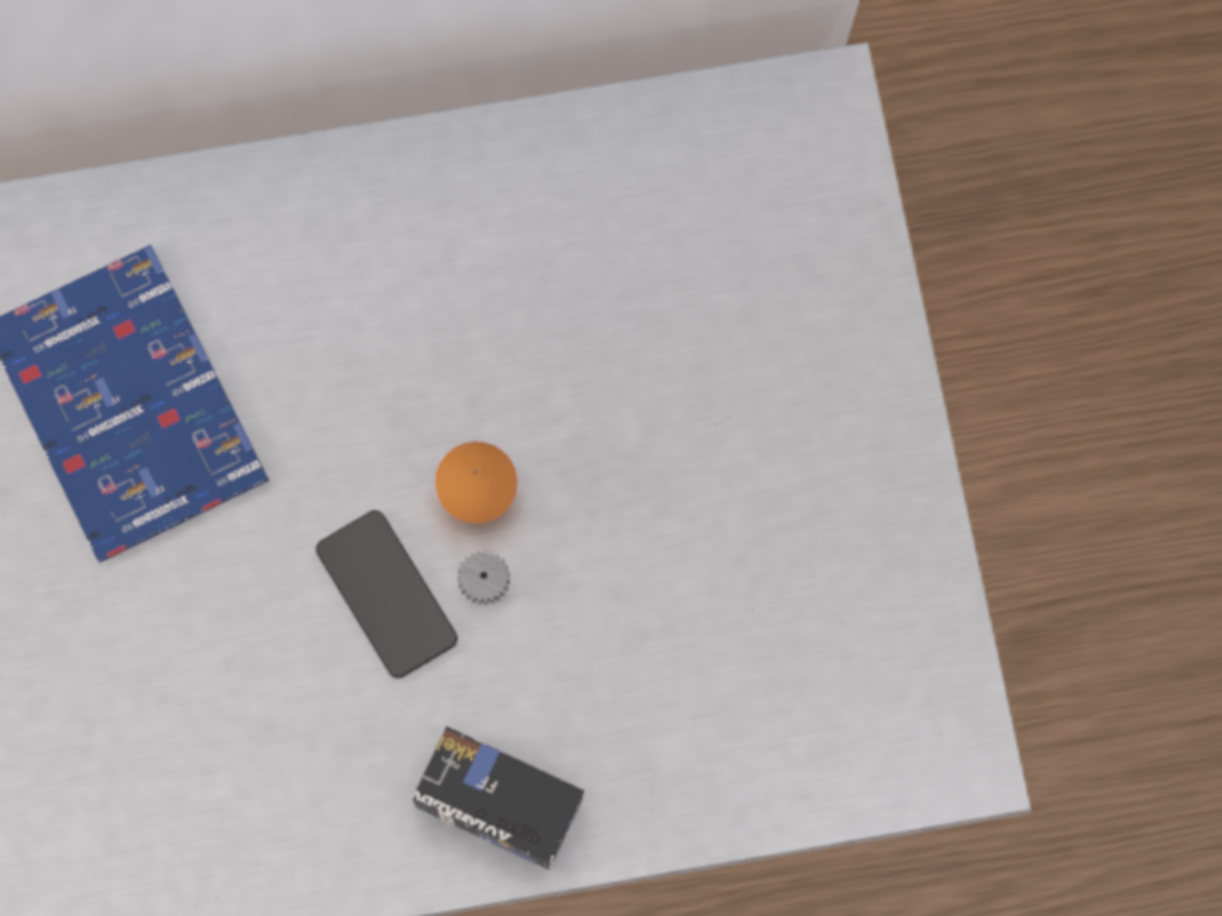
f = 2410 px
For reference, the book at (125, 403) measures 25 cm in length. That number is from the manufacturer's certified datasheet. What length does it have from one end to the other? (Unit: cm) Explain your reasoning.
Physical size = 25.0 cm (as stated)
Answer: 25.0 cm
